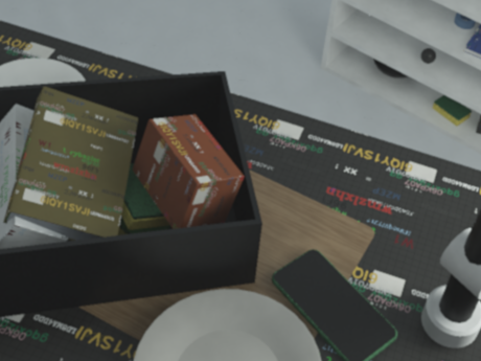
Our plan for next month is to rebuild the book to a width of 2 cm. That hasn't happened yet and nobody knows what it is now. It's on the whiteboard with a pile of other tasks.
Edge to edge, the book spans 12 cm.
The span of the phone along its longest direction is 16 cm.
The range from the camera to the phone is 101 cm.
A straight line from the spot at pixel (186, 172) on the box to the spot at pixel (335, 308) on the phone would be 25 cm long.
